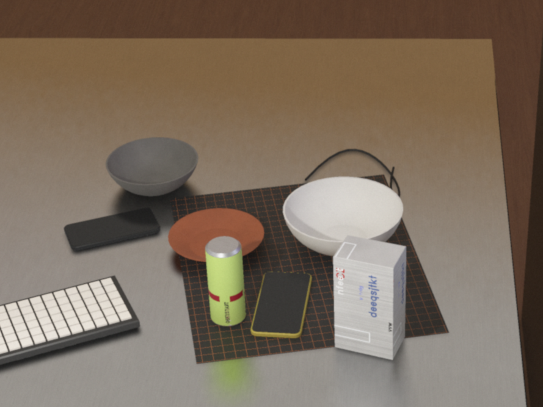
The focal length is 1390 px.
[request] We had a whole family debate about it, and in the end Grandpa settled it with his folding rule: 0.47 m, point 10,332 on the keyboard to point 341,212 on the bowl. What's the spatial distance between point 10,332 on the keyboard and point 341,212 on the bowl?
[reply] 0.47 m
